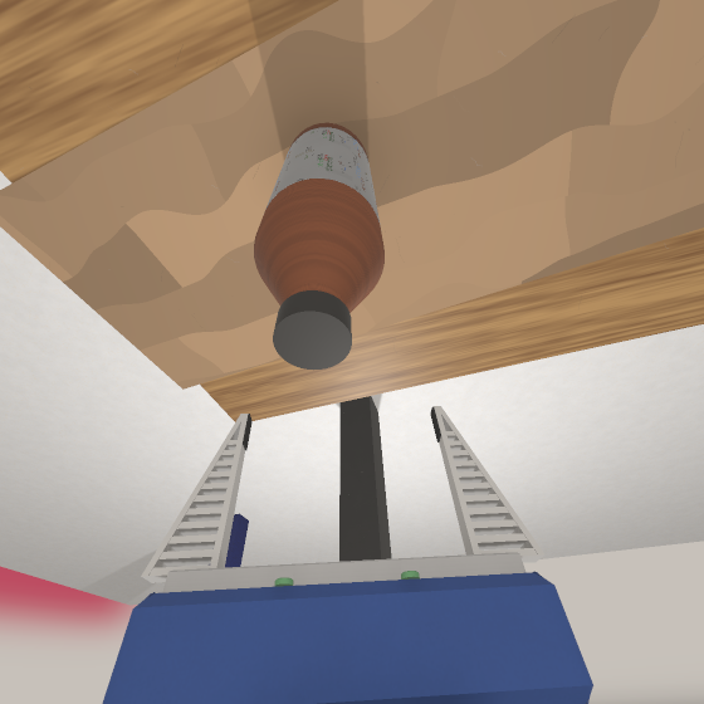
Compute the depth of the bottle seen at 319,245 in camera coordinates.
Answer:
Approx. 0.148 m
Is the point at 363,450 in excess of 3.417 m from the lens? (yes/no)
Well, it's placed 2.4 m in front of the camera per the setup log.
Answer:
No
